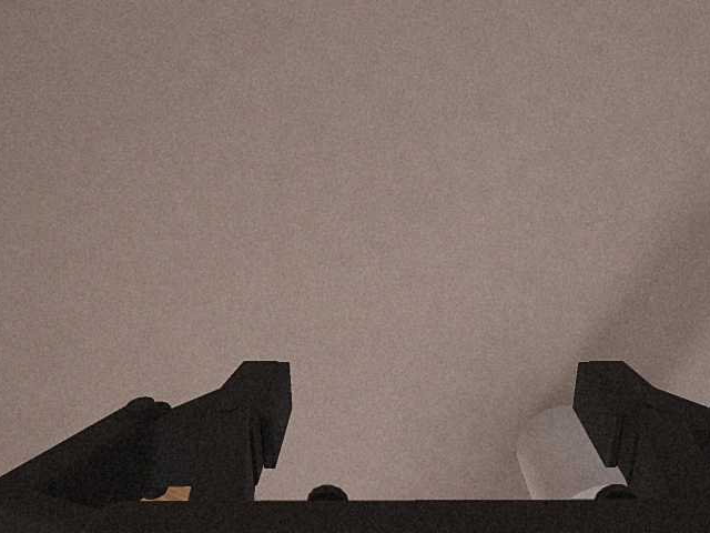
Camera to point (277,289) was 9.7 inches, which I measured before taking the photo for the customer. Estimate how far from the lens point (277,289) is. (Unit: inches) 9.7 inches
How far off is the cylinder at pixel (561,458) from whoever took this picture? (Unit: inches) approximately 9.2 inches
